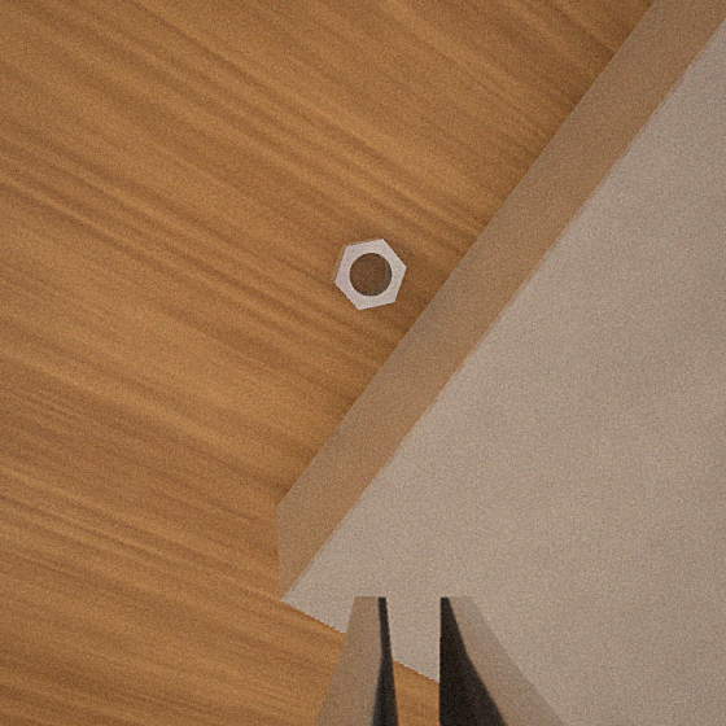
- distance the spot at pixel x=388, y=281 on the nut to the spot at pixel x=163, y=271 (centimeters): 7
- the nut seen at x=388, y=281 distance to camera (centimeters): 18
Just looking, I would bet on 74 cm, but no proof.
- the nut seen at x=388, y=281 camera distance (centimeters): 18
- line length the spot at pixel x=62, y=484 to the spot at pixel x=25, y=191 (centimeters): 9
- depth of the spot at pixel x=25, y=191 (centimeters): 16
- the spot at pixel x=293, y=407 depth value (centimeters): 19
